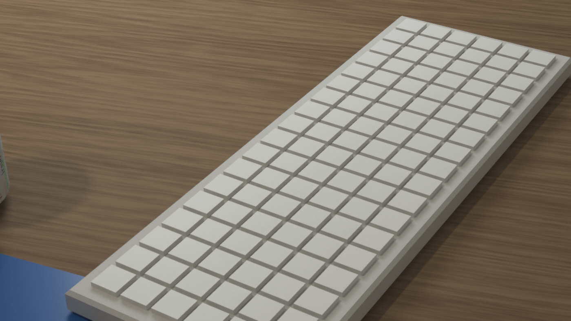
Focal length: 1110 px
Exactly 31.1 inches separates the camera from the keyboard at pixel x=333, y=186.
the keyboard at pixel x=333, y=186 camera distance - 31.1 inches.
